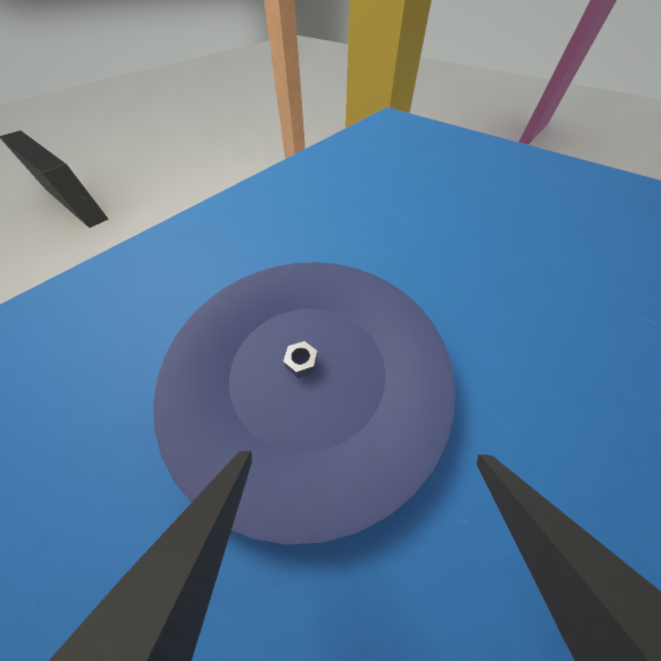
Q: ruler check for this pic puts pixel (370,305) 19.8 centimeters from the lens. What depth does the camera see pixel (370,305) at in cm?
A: 19.8
